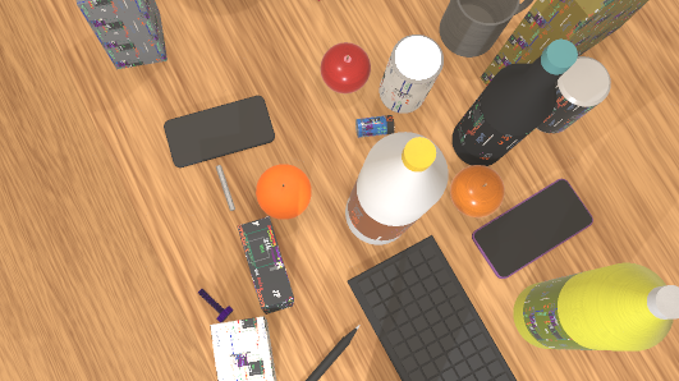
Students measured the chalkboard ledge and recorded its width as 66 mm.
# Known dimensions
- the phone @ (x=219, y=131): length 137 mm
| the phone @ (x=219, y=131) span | 137 mm |
